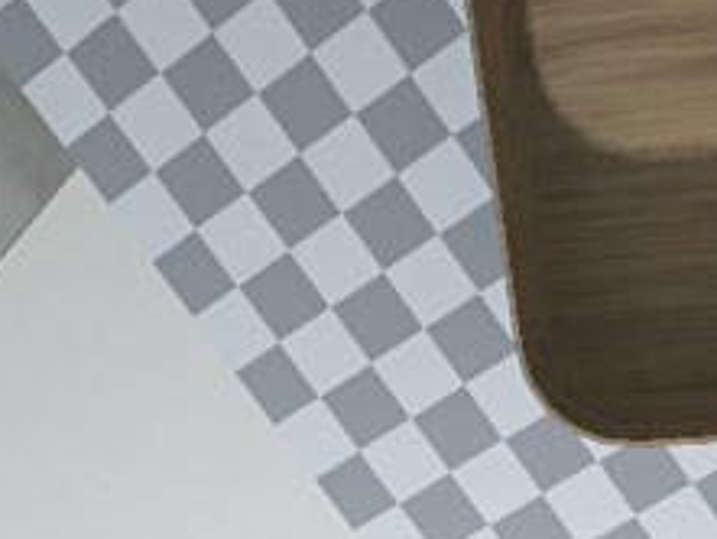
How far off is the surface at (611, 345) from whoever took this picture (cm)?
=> About 44.9 cm
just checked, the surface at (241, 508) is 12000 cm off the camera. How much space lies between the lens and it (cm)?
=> About 51.6 cm, going by the photo. Is 12000 cm a typo?
